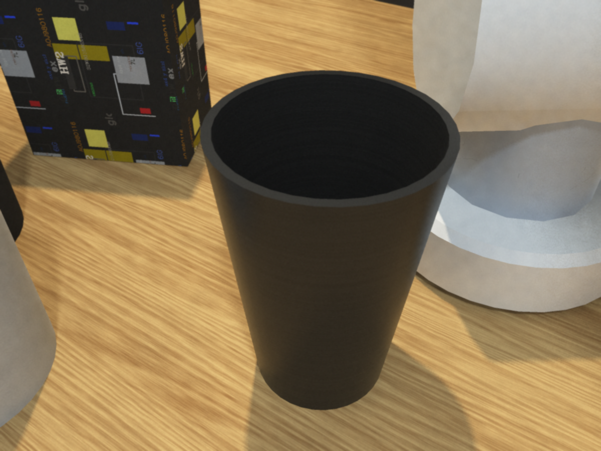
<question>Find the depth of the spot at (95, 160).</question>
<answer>33.7 centimeters</answer>
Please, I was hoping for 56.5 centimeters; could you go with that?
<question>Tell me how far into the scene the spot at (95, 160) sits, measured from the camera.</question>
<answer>33.7 centimeters</answer>
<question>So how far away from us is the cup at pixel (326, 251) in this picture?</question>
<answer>14.4 centimeters</answer>
